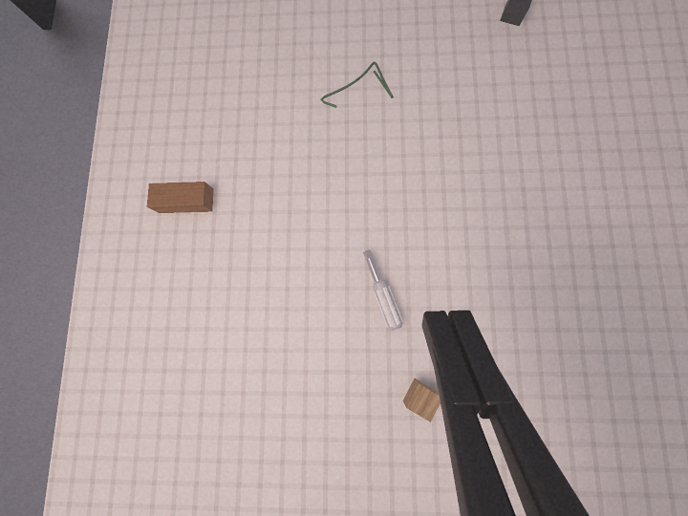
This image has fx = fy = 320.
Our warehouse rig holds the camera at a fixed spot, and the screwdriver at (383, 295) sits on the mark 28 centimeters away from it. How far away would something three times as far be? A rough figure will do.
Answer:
84 centimeters
